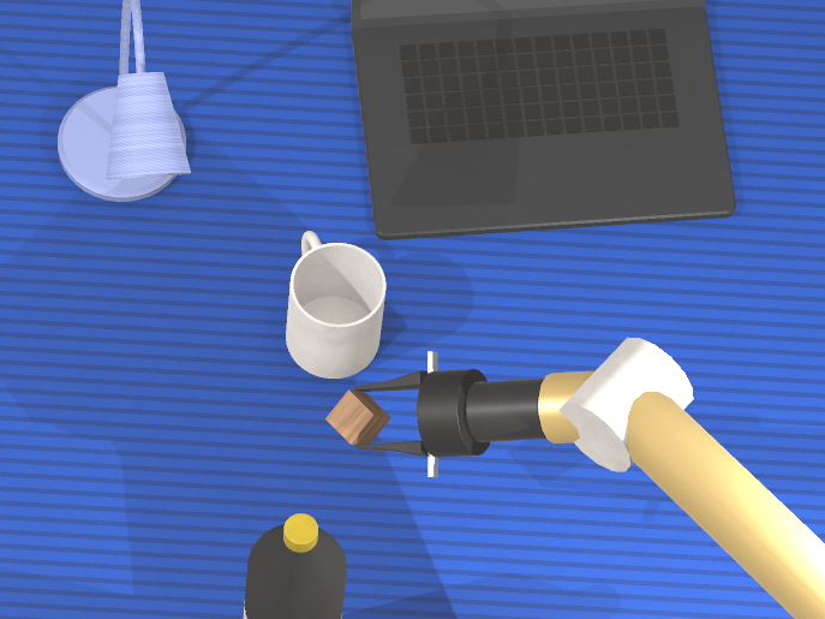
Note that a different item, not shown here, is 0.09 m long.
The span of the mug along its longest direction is 0.13 m.
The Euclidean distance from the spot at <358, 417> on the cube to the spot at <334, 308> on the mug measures 0.32 m.
